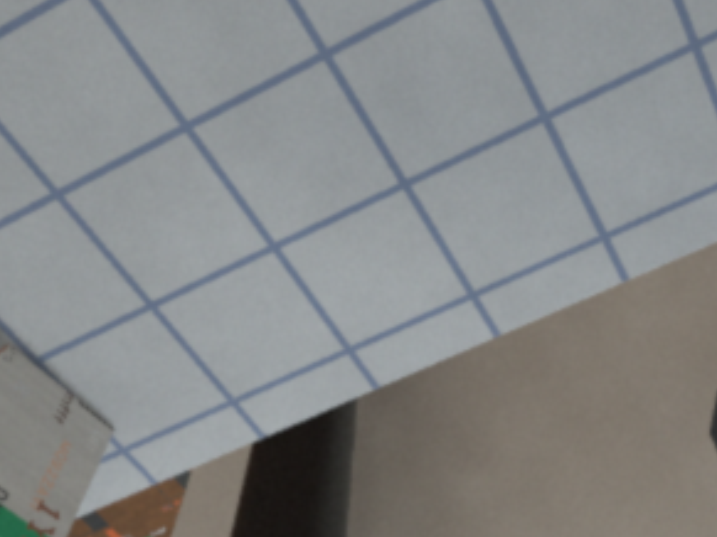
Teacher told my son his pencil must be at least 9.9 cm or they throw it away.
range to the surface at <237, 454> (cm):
94
